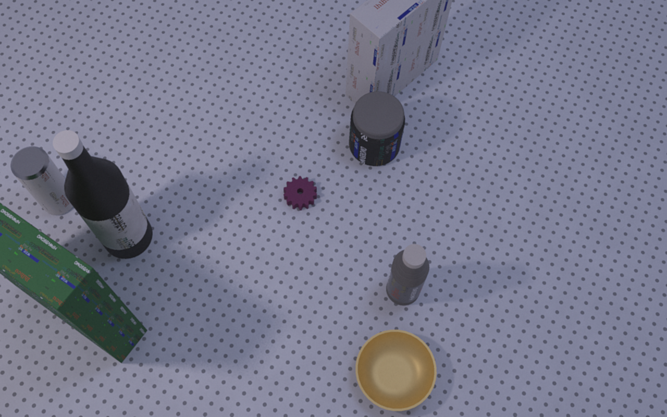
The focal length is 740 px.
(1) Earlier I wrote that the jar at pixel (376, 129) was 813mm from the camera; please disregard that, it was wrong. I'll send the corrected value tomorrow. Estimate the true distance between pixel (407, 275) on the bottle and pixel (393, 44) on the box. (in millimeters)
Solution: I'd say 340mm.
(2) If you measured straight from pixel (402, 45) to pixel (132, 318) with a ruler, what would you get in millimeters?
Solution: Looks like 553mm.
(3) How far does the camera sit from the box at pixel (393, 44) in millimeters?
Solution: The camera is 1078mm from the box at pixel (393, 44).
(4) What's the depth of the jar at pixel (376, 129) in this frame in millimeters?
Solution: It's 1102mm away.
